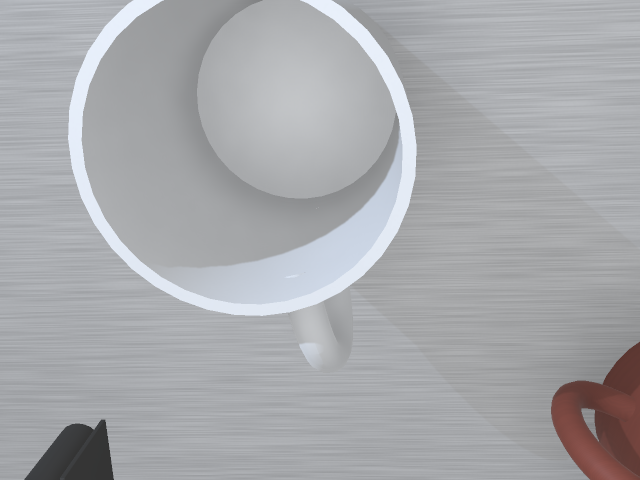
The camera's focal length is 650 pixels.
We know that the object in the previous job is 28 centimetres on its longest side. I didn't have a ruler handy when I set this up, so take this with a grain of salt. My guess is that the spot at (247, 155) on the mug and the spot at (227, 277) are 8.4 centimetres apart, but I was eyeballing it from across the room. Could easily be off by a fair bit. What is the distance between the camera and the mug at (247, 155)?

23.9 centimetres

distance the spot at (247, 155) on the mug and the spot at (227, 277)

8.1 centimetres

